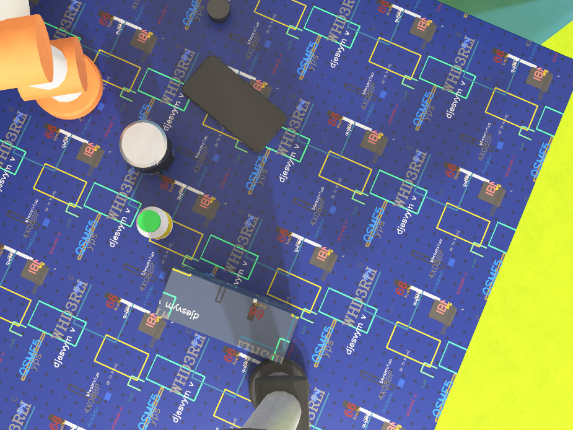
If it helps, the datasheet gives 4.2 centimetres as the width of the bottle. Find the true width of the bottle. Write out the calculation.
Real size = 4.2 cm, as given
There's nothing to calculate: the width is 4.2 cm.
